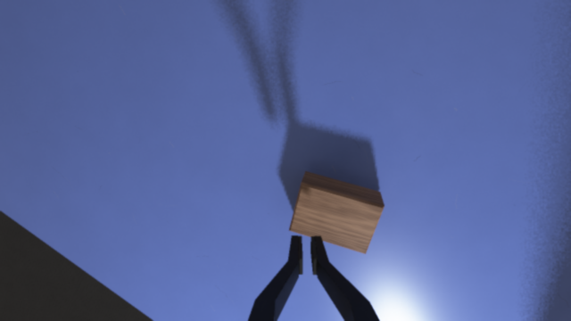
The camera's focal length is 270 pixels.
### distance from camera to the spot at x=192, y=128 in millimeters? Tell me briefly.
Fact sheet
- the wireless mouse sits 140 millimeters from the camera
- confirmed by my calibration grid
219 millimeters from the camera.

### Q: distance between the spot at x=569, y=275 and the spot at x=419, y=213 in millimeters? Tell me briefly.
Looks like 113 millimeters.

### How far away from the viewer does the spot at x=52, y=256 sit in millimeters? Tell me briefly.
About 1515 millimeters.

